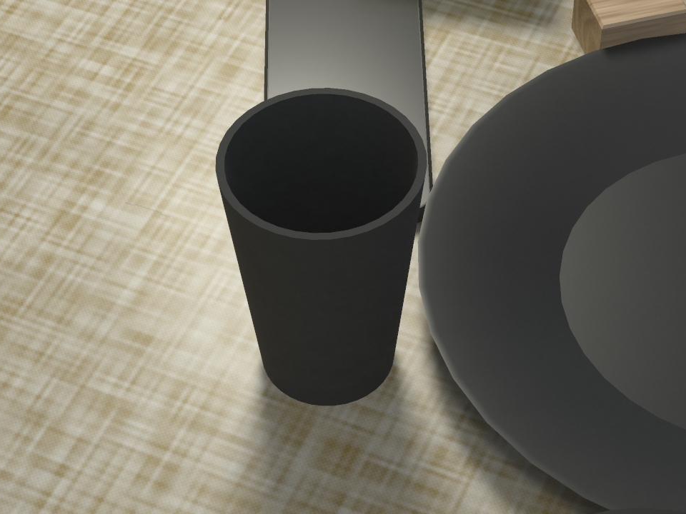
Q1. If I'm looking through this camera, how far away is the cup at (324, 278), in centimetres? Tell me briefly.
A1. Maybe 64.5 cm.

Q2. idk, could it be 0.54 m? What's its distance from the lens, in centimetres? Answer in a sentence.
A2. That's 64.5 cm.

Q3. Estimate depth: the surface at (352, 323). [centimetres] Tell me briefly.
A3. About 67.1 cm from the camera.

